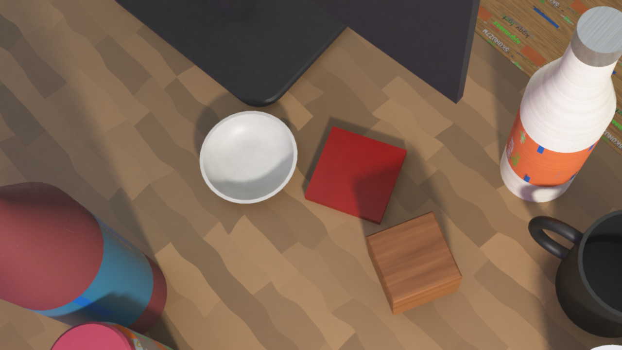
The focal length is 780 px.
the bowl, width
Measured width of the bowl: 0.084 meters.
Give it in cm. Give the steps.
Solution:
True size ≈ 8.4 cm, as given
Answer: 8.4 cm
